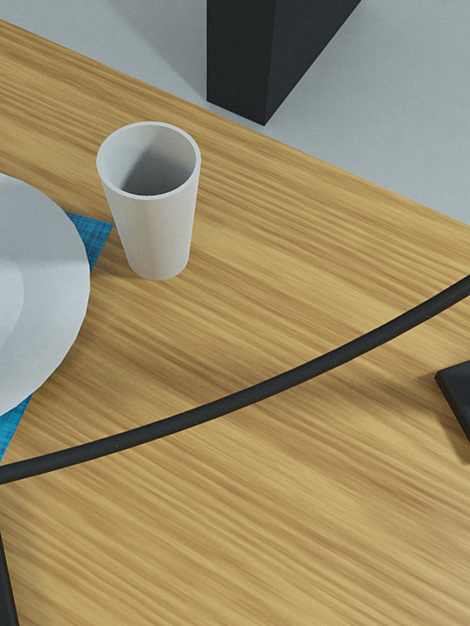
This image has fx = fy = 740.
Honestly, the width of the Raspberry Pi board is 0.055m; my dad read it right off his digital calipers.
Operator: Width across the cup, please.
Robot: 0.06m
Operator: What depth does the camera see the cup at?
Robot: 0.515m
